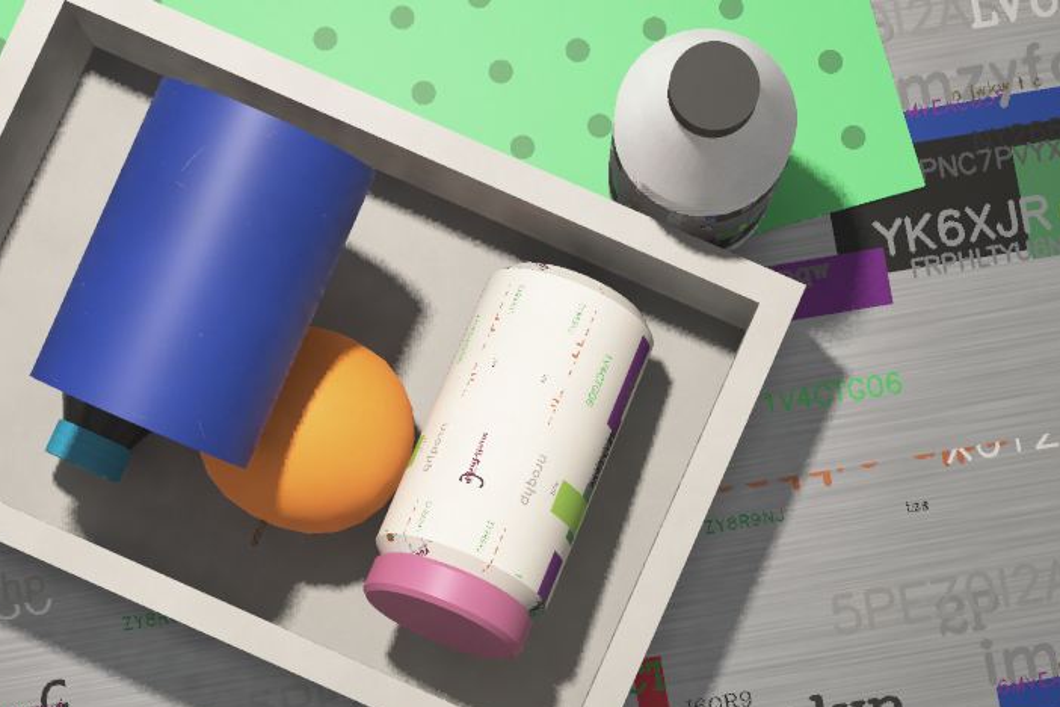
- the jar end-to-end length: 14.3 cm.
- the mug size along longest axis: 11.1 cm.
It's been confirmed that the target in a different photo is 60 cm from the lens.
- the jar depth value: 103.7 cm.
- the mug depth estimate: 97.1 cm.
